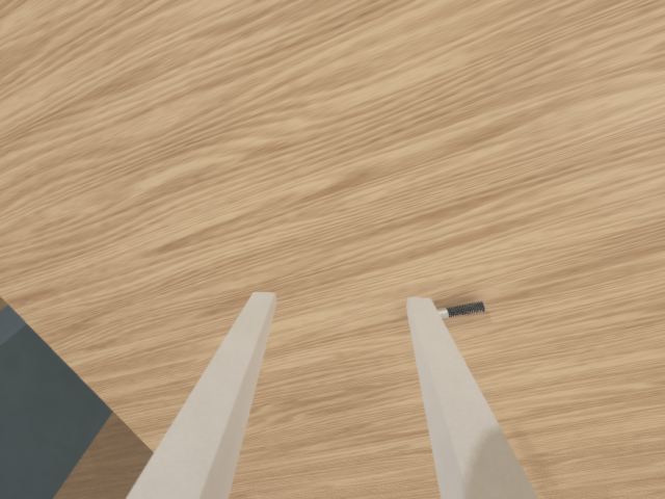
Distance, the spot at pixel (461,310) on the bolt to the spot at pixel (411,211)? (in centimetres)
8.1 centimeters.
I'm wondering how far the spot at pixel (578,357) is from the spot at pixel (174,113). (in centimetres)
33.3 centimeters.
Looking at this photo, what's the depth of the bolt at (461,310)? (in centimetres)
24.8 centimeters.
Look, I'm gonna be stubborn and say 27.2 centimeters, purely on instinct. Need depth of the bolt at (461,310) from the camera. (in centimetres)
24.8 centimeters.
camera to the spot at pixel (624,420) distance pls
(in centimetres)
30.4 centimeters.
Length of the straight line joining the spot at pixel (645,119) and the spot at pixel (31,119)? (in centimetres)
35.1 centimeters.
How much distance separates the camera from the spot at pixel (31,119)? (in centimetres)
21.3 centimeters.
